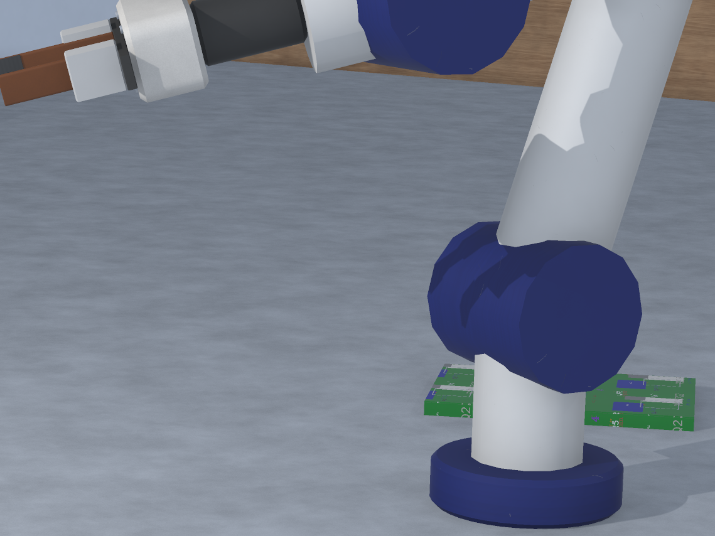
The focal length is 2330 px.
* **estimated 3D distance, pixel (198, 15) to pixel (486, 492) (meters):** 0.42
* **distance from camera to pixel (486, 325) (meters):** 1.63
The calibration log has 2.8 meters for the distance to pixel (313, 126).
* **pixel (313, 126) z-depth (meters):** 2.8
